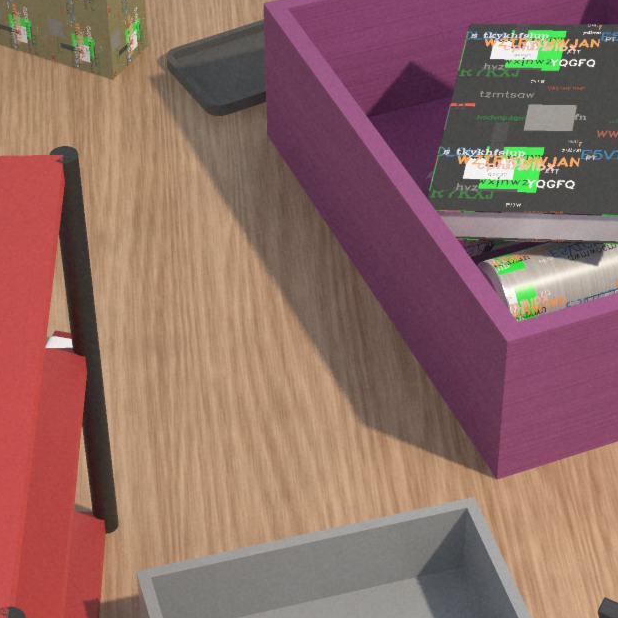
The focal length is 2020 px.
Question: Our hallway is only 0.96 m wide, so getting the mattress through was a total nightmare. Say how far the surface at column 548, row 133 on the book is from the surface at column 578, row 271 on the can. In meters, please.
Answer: 0.1 m

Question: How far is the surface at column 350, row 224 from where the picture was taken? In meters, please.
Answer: 1.43 m

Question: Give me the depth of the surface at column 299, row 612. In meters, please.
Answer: 1.2 m

